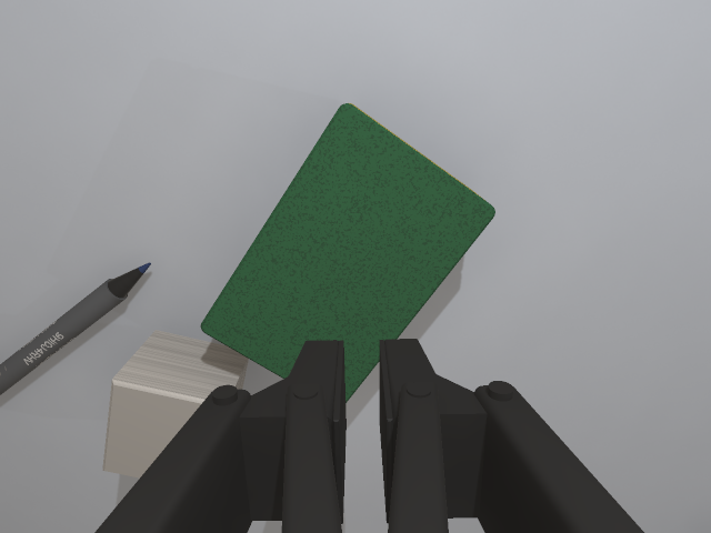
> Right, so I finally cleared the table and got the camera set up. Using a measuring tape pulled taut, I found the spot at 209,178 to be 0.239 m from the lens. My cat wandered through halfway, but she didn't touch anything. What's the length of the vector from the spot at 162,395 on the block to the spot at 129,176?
0.109 m.
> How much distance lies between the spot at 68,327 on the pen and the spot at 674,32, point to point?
0.326 m.
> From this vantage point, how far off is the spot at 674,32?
0.217 m.
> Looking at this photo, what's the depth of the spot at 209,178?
0.239 m.
